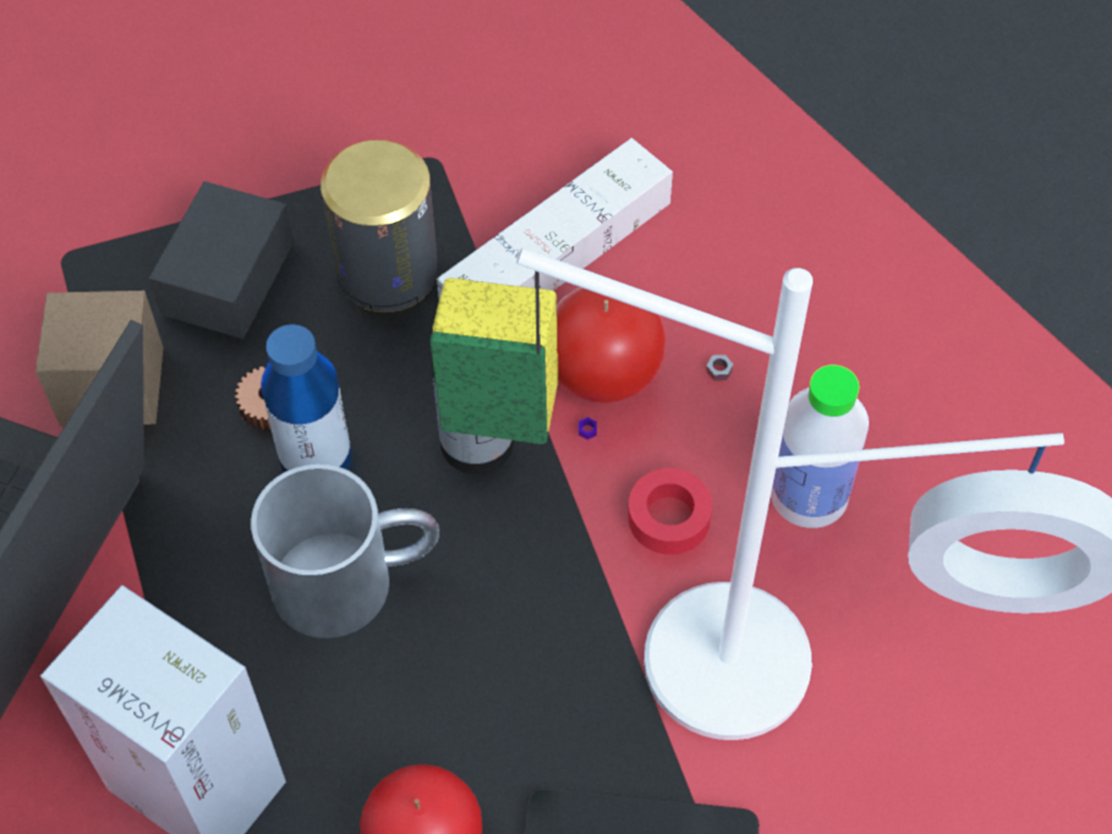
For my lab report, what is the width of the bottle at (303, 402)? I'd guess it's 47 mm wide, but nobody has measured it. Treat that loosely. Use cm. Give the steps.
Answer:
Distance from the camera ≈ 118.3 cm
Edge pixels: (266, 407), (339, 393)
Span in pixels = sqrt((339 - 266)^2 + (407 - 393)^2) = 74 px
Focal length ≈ 1860 px
True span = distance from the camera * span in pixels / focal length = 118.3 * 74 / 1860 = 4.7 cm
